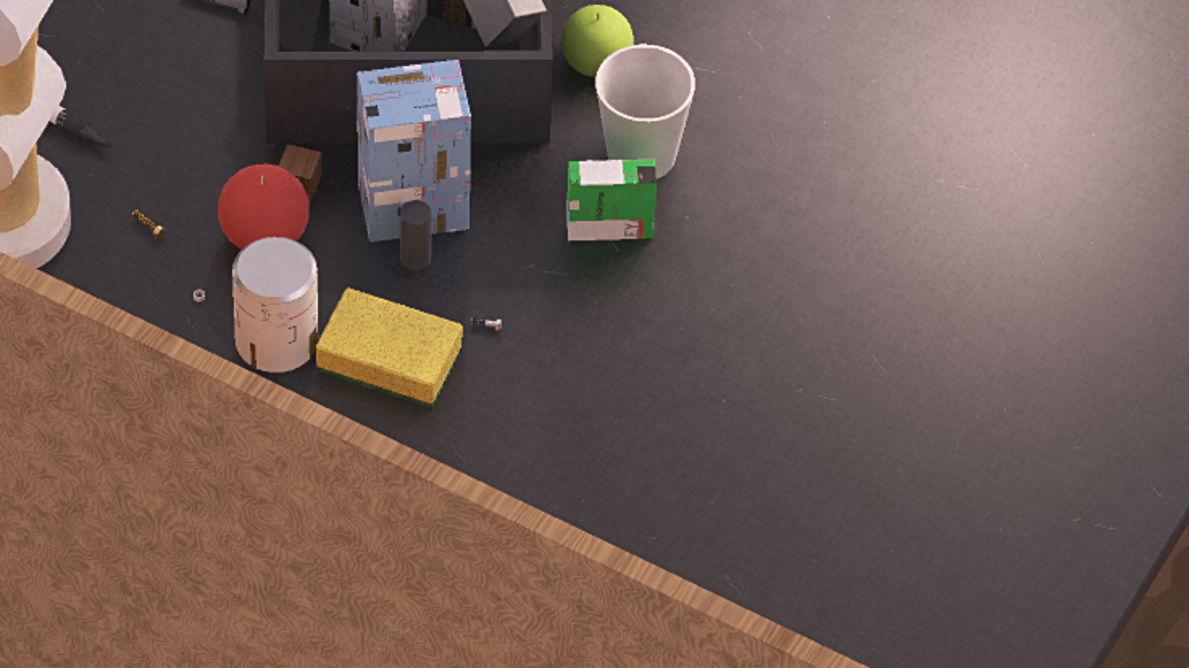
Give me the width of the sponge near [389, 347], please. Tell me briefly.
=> The width of the sponge near [389, 347] is 8 centimeters.
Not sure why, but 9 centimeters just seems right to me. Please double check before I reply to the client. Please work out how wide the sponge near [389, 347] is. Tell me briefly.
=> Width-wise, the sponge near [389, 347] comes in at 8 centimeters.
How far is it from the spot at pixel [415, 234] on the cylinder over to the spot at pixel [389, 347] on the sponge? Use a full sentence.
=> The distance from the spot at pixel [415, 234] on the cylinder to the spot at pixel [389, 347] on the sponge is 12 centimeters.
